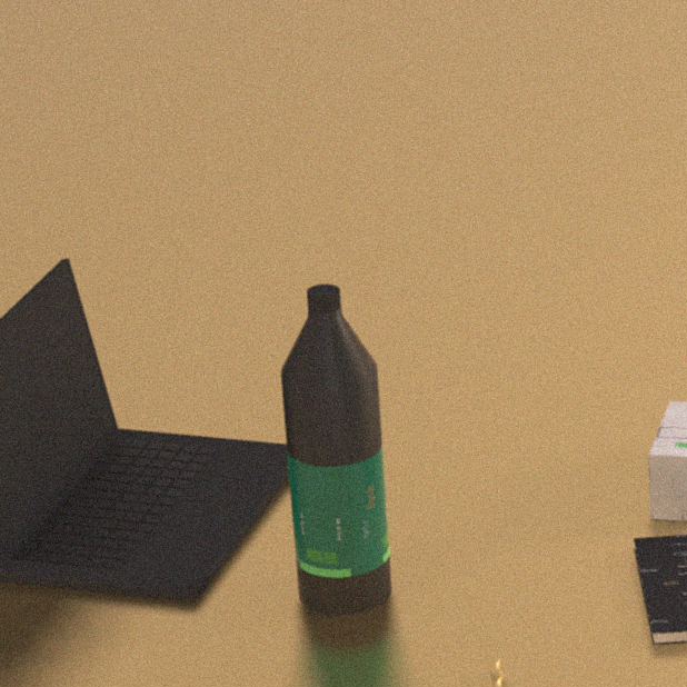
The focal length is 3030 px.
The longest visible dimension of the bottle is 32 cm.
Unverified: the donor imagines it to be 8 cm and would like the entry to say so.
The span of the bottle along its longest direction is 32 cm.
